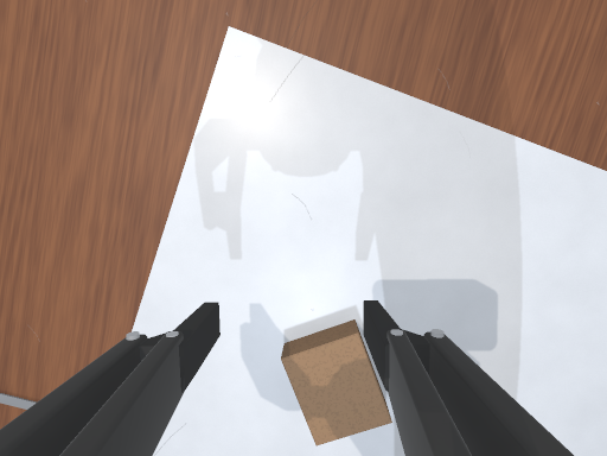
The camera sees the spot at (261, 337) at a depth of 23 centimetres.
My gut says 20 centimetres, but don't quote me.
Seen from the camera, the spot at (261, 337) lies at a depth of 23 centimetres.
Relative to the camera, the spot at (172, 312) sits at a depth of 23 centimetres.
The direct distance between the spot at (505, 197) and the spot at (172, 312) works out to 24 centimetres.
